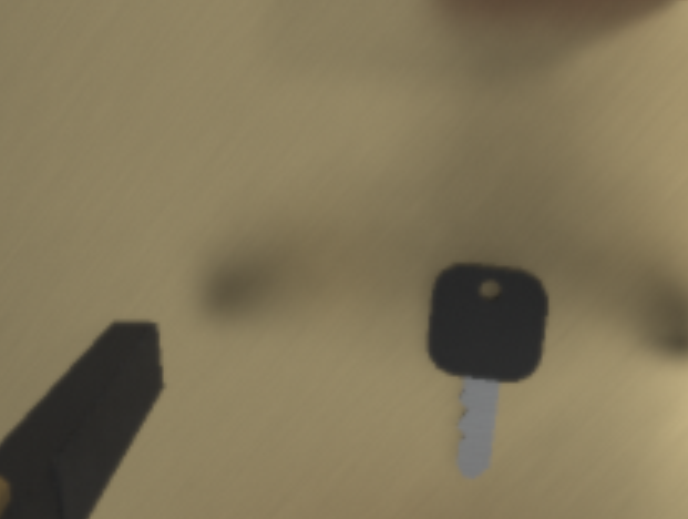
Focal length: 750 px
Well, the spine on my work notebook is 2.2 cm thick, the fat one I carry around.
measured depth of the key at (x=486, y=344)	14.2 cm
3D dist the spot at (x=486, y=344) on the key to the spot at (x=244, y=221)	5.3 cm
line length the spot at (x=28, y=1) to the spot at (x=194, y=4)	3.3 cm
